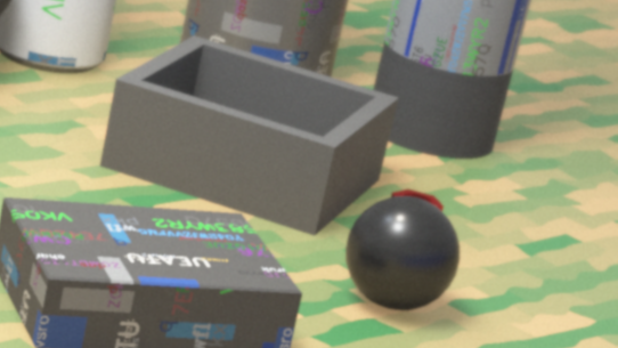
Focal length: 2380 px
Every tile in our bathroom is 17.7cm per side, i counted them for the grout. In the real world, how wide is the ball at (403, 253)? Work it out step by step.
Distance ≈ 88.1 cm
Edge pixels: (346, 253), (460, 253)
Apparent span = 460 - 346 = 114 px
Physical span = distance * apparent span / focal length = 88.1 * 114 / 2380 = 4.2 cm
